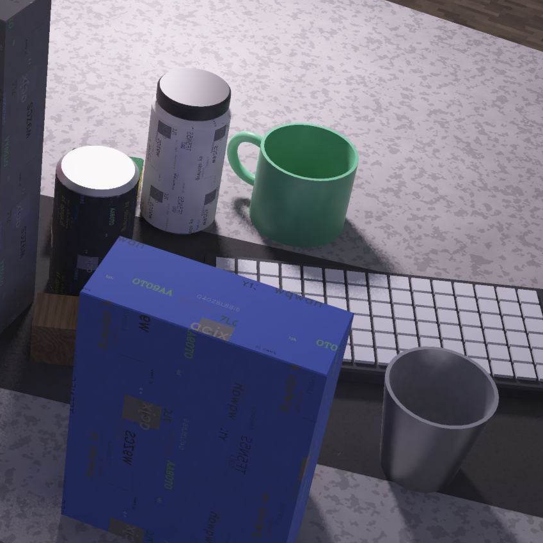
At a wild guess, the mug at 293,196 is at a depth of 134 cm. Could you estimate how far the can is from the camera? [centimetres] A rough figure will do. 106 cm
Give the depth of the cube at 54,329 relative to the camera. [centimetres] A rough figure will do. 105 cm
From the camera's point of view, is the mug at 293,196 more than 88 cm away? yes
